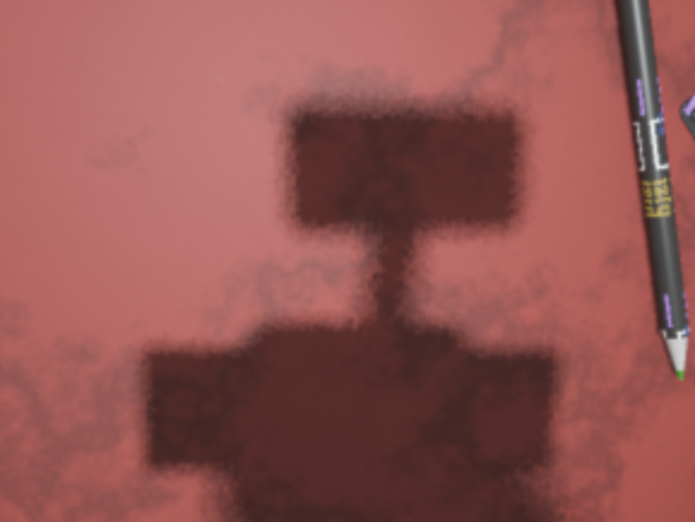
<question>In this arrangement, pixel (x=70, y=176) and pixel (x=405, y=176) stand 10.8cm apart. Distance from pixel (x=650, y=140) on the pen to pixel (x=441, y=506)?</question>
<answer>approximately 15.2cm</answer>
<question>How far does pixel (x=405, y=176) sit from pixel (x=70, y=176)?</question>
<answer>10.8cm</answer>
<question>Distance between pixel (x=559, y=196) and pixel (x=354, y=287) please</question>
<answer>approximately 7.9cm</answer>
